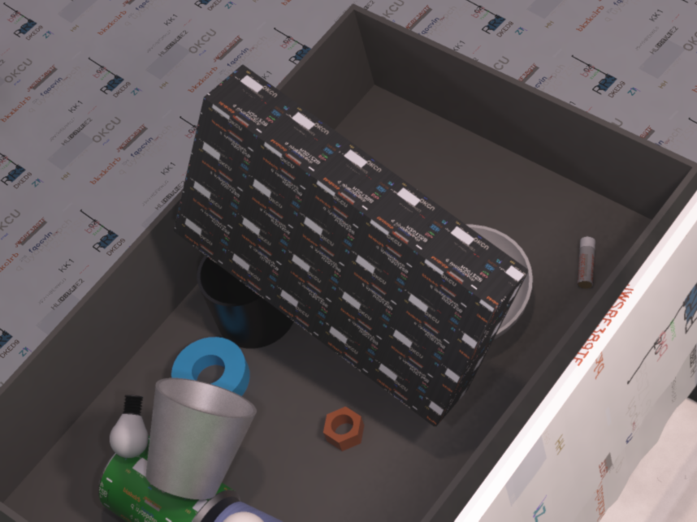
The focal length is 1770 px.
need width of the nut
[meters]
0.04m
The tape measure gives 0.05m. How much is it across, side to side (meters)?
0.05m
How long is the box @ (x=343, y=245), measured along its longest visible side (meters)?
0.41m
